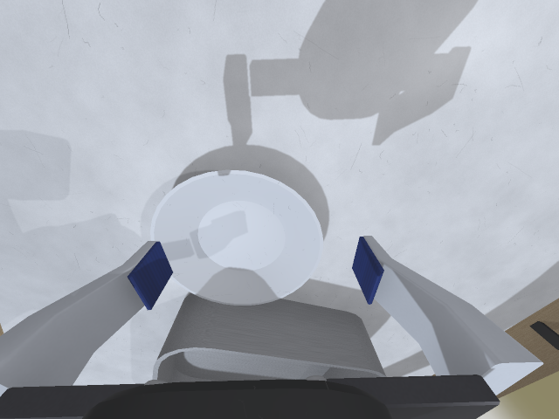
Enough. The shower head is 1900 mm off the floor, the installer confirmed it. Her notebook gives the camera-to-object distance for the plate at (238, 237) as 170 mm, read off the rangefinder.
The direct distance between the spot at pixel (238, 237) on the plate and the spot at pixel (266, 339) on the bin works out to 96 mm.
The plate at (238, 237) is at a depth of 170 mm.
